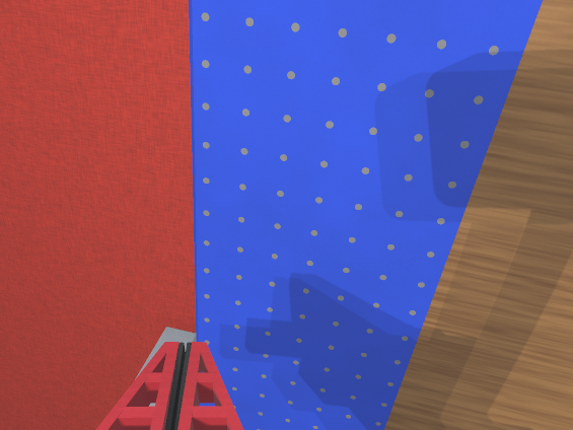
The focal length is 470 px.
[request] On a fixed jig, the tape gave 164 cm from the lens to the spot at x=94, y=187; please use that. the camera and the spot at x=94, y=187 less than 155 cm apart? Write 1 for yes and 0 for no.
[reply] 0
